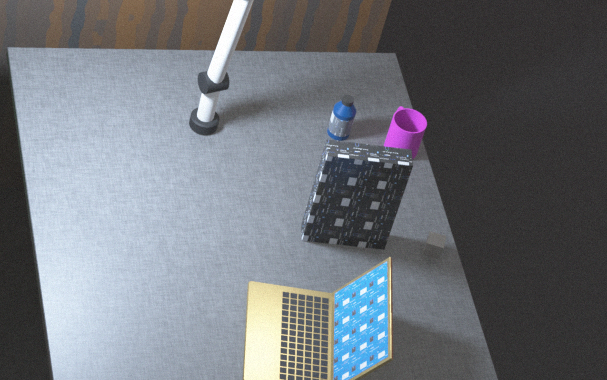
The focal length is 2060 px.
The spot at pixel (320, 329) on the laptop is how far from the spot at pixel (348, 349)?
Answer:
11 cm
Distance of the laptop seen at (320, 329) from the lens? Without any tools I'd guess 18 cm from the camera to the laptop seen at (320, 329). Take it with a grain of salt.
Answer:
480 cm
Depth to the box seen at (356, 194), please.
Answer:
488 cm
